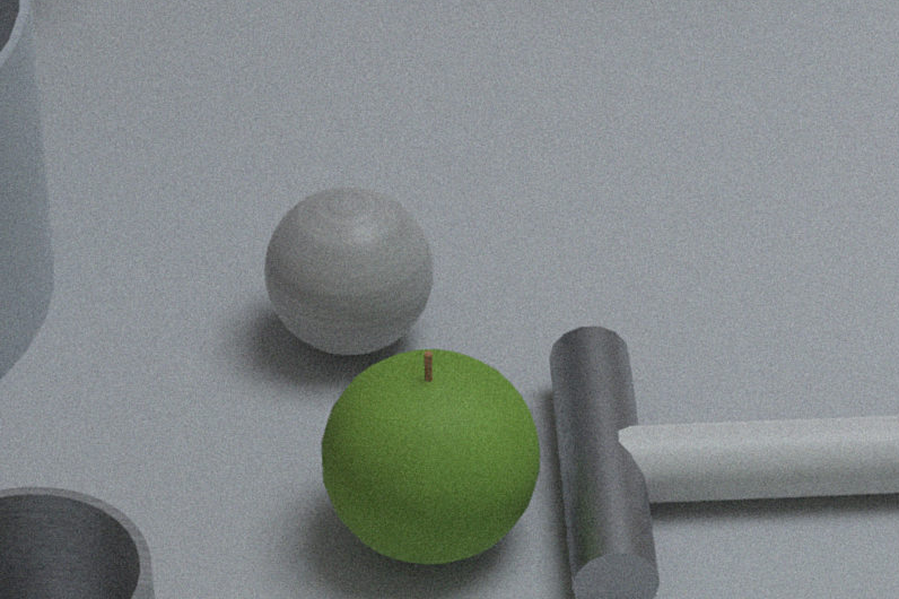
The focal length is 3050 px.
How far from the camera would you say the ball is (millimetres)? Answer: approx. 998 millimeters
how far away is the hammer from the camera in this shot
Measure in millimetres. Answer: approx. 973 millimeters
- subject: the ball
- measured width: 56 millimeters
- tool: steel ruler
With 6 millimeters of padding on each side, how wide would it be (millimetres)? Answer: 68 millimeters
